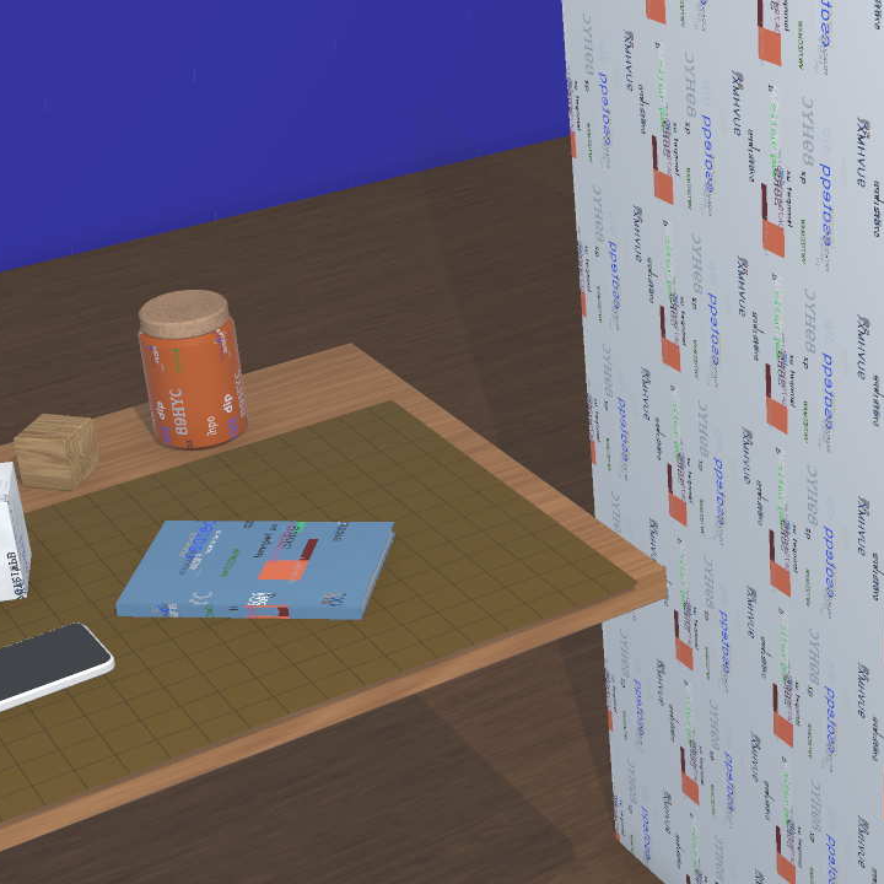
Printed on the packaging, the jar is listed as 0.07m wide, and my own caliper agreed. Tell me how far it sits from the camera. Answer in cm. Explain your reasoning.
Physical span = 7.0 cm (as stated)
Edges: (145, 377), (240, 363)
Span in the image = sqrt((240 - 145)**2 + (377 - 363)**2) = 96 px
Focal length ~ 2120 px
Distance = focal length * physical span / span in the image = 2120 * 7.0 / 96 = 154.6 cm
